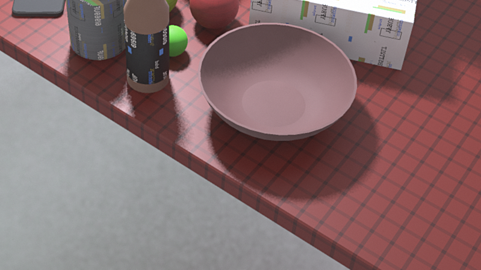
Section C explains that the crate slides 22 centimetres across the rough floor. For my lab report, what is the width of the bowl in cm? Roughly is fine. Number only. 19
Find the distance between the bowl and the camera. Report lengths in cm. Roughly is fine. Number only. 102
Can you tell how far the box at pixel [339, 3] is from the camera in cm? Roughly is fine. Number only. 102
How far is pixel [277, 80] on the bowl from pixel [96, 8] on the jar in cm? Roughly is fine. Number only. 24
